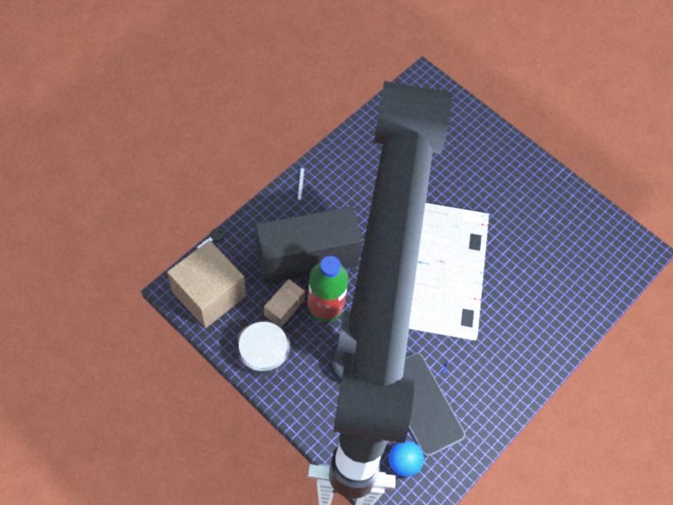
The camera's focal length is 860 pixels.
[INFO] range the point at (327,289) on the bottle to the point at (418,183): 53.2 cm
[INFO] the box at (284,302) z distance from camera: 138.8 cm
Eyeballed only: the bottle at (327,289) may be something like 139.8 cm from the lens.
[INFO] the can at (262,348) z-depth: 135.7 cm
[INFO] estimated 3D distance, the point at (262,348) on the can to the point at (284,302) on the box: 8.4 cm
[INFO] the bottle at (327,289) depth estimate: 131.6 cm
